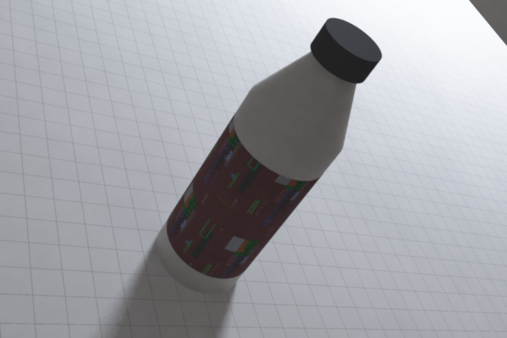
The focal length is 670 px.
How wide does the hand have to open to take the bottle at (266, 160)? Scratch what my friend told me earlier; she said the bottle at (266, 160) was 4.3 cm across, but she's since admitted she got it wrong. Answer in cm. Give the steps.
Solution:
Depth ≈ 32.8 cm
Opposite edges: (226, 126), (313, 185)
Span in pixels = sqrt((313 - 226)^2 + (185 - 126)^2) = 105 px
Real span = depth * span in pixels / focal length = 32.8 * 105 / 670 = 5.1 cm
